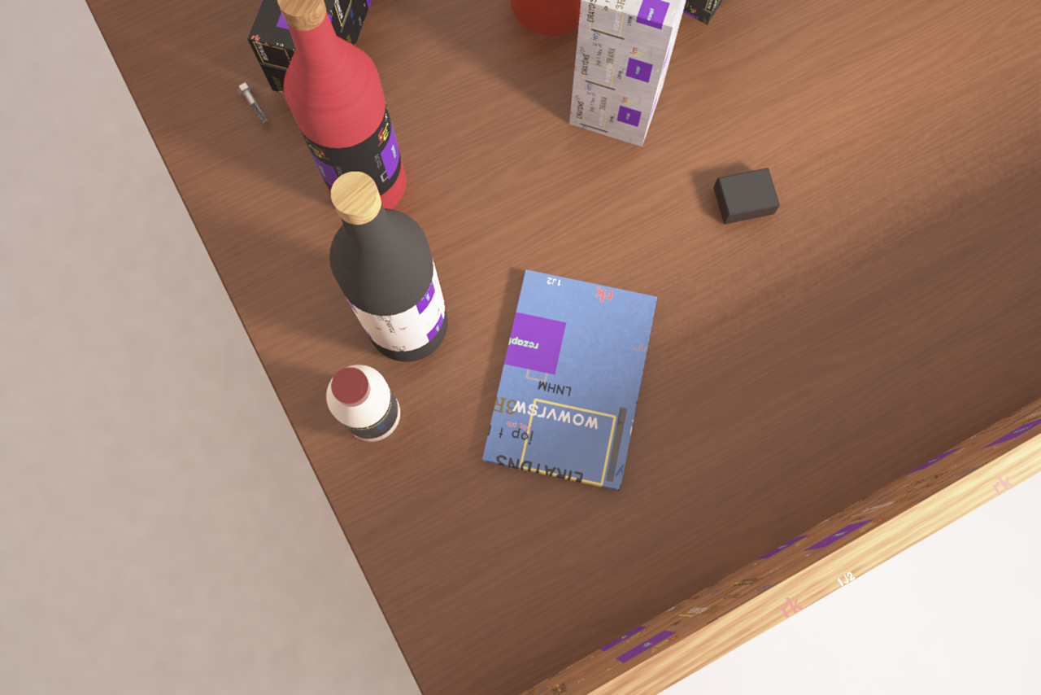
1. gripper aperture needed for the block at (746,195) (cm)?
5.5 centimetres
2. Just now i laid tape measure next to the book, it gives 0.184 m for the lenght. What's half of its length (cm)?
9.2 centimetres
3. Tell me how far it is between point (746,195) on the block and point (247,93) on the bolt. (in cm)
50 centimetres
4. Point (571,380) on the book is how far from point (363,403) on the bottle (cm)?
20.2 centimetres
